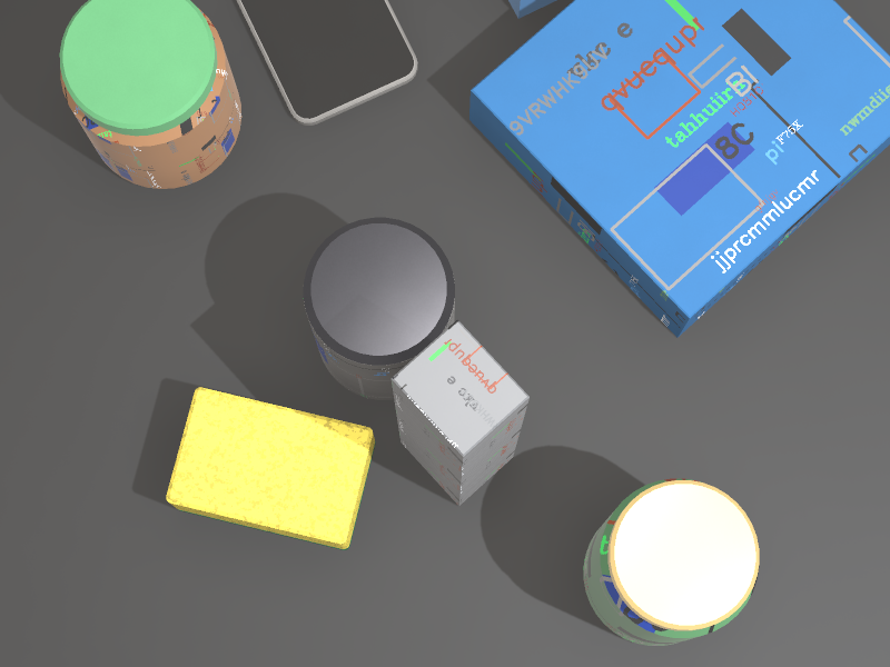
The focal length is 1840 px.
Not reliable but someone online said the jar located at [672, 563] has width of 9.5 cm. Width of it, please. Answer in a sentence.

The span of the jar located at [672, 563] from edge to edge is 7.4 cm.

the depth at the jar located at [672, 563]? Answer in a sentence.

The z-distance from the camera to the jar located at [672, 563] is 84.3 cm.

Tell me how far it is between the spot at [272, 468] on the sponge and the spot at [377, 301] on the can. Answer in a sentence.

A straight line from the spot at [272, 468] on the sponge to the spot at [377, 301] on the can would be 11.5 cm long.

